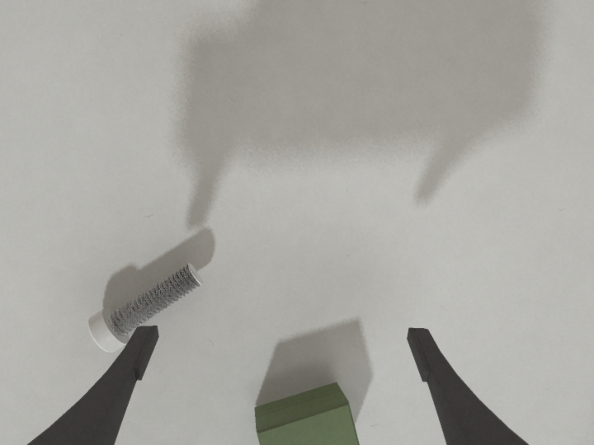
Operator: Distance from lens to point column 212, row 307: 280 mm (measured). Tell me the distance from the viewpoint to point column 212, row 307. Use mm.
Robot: The camera is separated from point column 212, row 307 by 280 mm.
